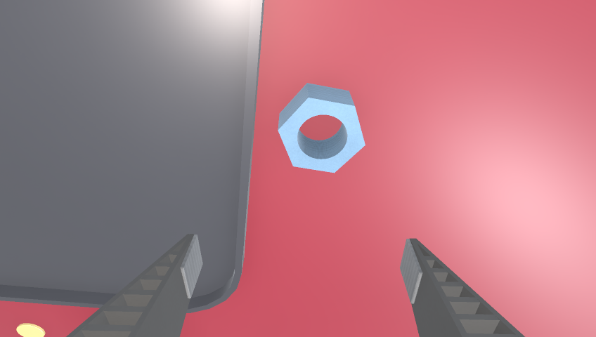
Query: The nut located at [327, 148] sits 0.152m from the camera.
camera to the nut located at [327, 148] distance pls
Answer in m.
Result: 0.152m
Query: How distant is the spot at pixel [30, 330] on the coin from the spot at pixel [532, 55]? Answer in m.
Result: 0.348m
